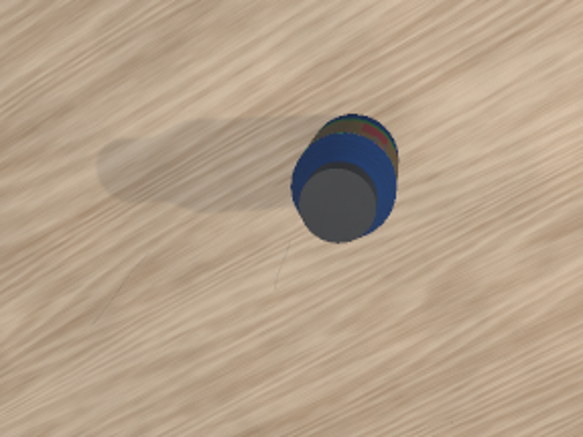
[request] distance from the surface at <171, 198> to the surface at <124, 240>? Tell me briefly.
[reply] About 0.036 meters apart.
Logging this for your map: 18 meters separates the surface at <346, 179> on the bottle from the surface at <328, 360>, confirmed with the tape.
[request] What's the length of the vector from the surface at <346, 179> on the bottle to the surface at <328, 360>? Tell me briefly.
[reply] 18 meters can't be right. It looks like about 0.156 meters.
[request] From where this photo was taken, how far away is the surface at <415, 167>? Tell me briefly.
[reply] It's roughly 0.37 meters from the lens.
